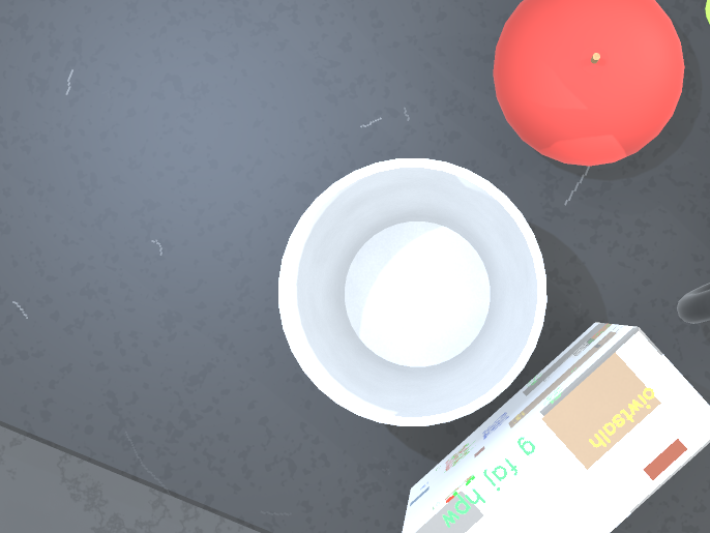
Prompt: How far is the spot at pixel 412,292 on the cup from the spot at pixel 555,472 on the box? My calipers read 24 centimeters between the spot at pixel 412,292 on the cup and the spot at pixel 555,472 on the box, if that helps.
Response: The straight-line distance between the spot at pixel 412,292 on the cup and the spot at pixel 555,472 on the box is 24 centimeters.

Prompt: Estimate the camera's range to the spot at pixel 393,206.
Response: The distance from the camera to the spot at pixel 393,206 is 94.8 centimeters.

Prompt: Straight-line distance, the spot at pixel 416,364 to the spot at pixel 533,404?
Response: The distance from the spot at pixel 416,364 to the spot at pixel 533,404 is 15.4 centimeters.

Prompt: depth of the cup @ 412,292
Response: The cup @ 412,292 sits 99.6 centimeters from the camera.

